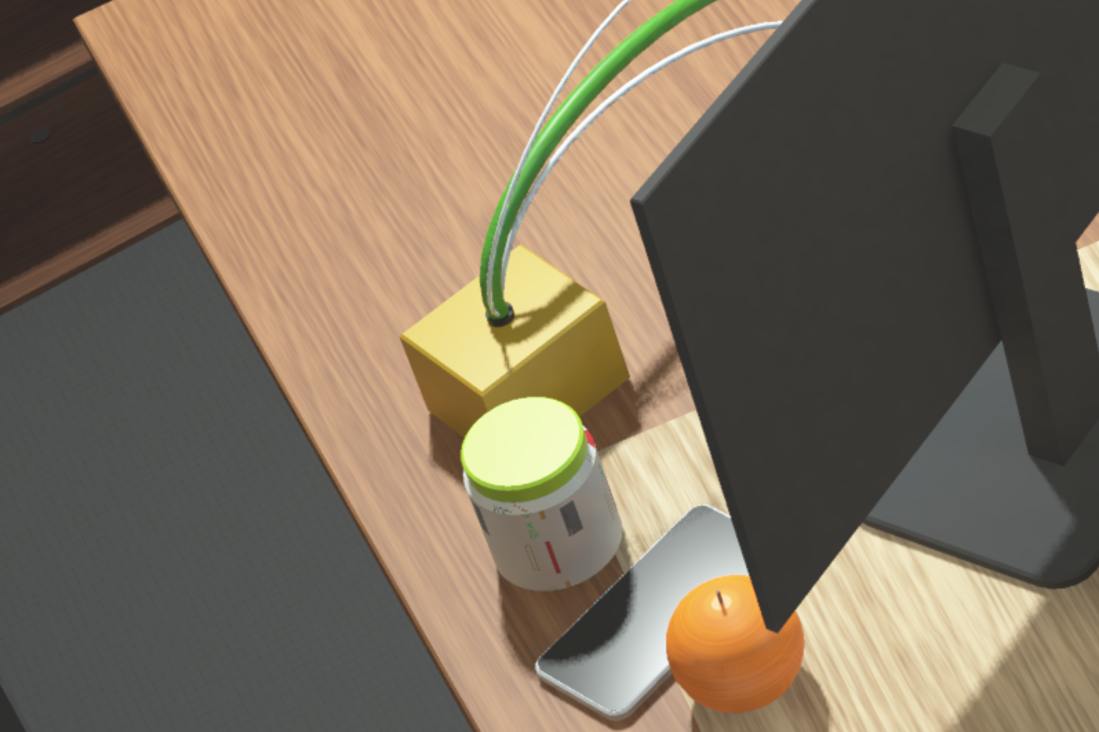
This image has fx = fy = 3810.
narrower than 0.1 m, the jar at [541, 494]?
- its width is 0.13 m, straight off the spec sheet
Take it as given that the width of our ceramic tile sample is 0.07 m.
no

